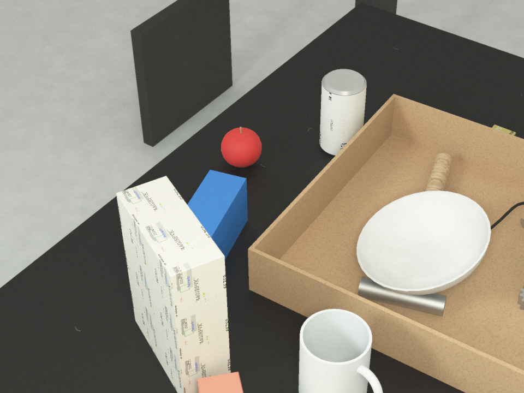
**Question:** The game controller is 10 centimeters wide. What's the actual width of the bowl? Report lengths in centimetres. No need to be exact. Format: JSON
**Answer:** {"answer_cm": 17}

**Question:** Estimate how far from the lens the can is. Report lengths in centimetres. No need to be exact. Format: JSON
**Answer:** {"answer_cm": 139}

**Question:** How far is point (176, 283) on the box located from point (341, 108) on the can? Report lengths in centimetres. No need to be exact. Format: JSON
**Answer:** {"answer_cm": 51}

